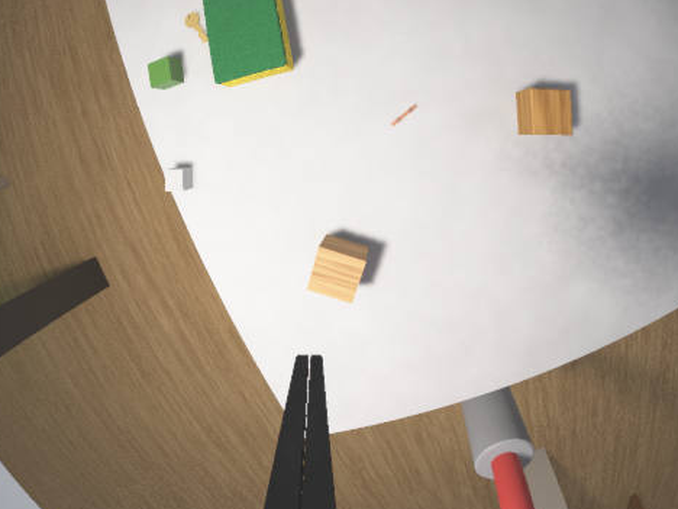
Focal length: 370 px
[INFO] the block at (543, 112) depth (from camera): 28.2 centimetres
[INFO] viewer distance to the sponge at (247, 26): 29.9 centimetres
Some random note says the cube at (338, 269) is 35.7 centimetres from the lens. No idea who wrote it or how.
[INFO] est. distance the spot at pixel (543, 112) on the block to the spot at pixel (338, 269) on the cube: 24.2 centimetres
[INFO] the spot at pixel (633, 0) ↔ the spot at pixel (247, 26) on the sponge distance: 43.4 centimetres
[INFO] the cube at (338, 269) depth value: 34.9 centimetres
